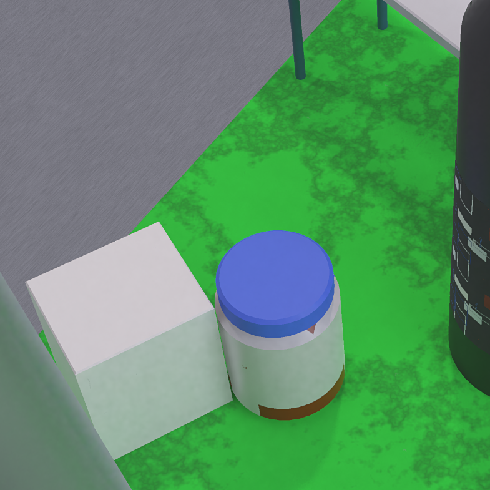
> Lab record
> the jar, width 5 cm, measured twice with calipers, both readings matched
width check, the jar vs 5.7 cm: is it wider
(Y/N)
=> N
